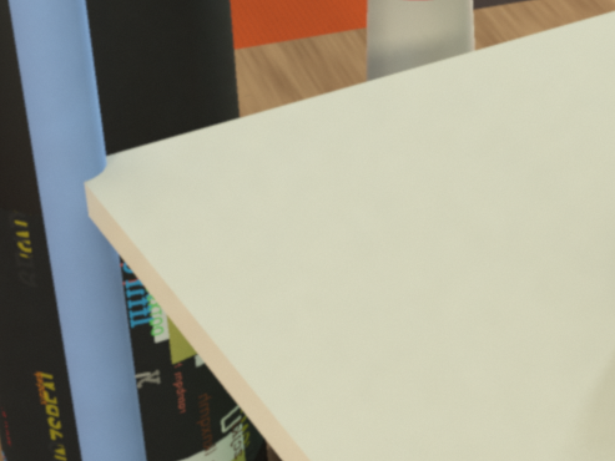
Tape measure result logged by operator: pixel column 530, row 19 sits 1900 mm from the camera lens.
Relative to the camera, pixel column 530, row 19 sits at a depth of 1900 mm.
